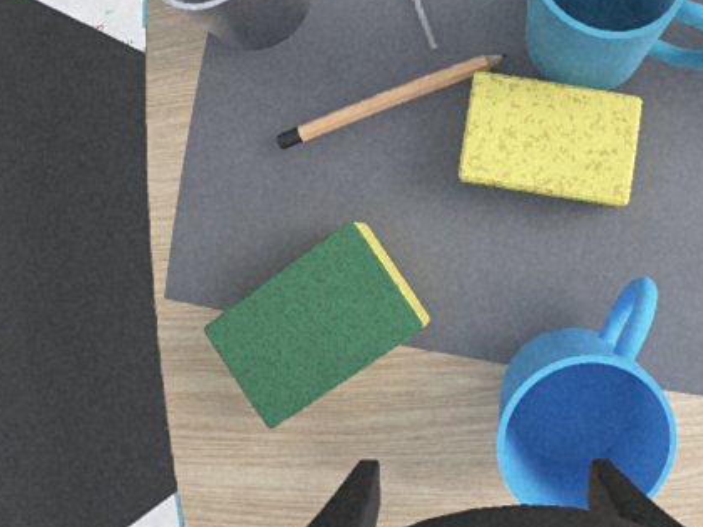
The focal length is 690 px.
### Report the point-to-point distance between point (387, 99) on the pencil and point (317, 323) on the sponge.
12.6 cm

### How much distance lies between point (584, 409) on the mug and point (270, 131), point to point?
23.5 cm

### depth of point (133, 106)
81.9 cm

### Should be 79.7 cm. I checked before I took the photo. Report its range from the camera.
79.7 cm

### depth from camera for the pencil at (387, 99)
35.6 cm

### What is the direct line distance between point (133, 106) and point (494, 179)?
59.7 cm

